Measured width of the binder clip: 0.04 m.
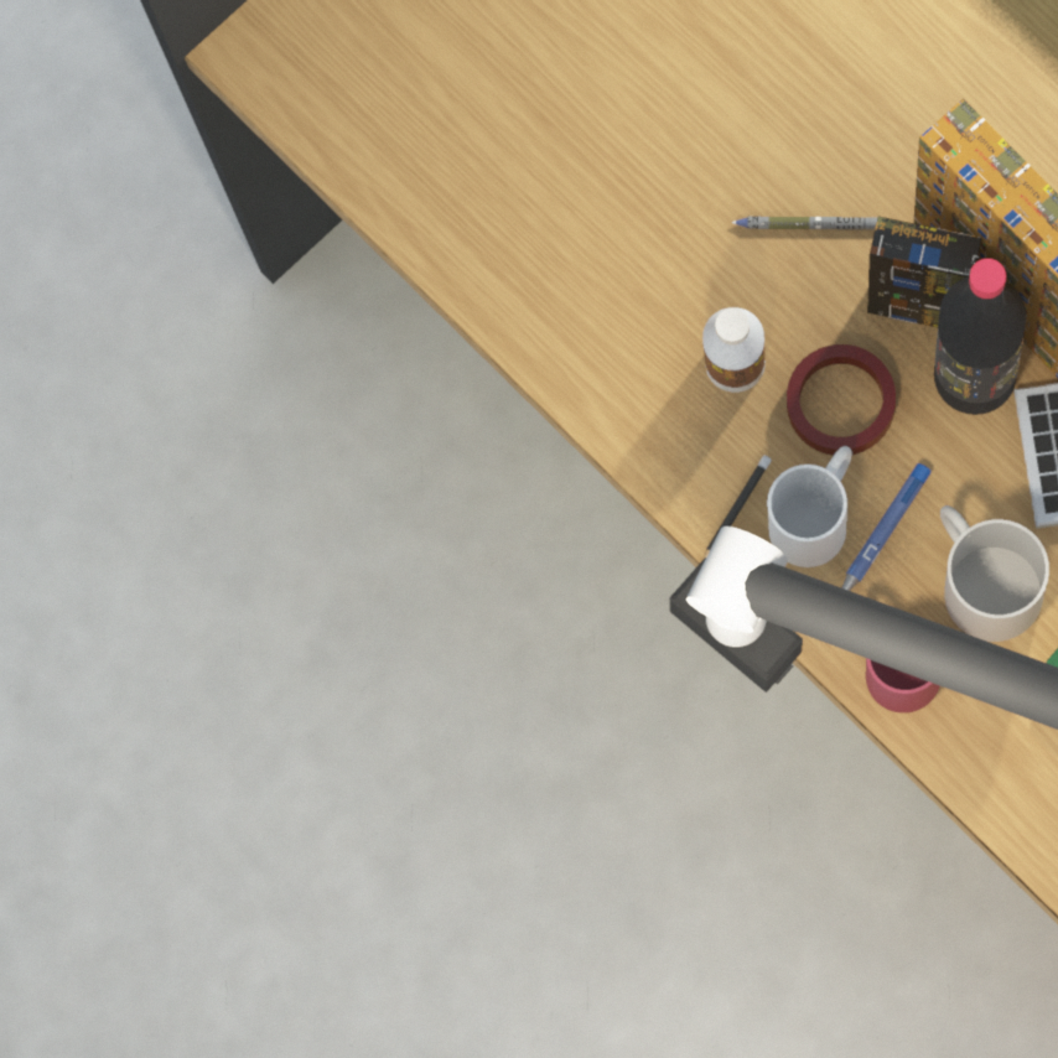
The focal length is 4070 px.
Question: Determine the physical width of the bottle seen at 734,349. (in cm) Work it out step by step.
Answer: Distance ≈ 364.3 cm
Opposite edges: (704, 351), (764, 348)
Span in the image = √((764 - 704)² + (351 - 348)²) = 60 px
True span = distance × span in the image / focal length = 364.3 × 60 / 4070 = 5.4 cm
